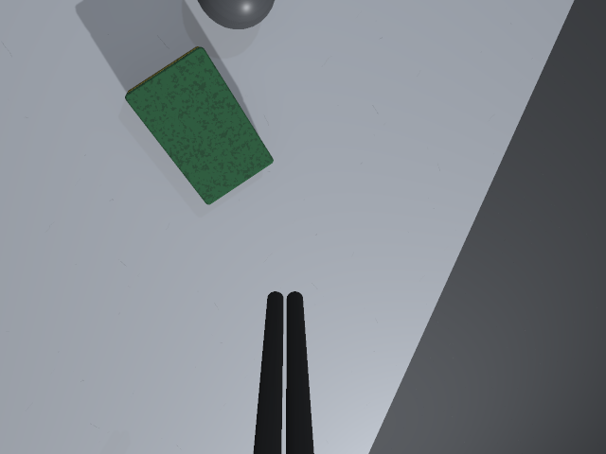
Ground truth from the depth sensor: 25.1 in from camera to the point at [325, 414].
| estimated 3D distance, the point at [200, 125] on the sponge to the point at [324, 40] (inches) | 6.1 |
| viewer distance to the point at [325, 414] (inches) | 25.1 |
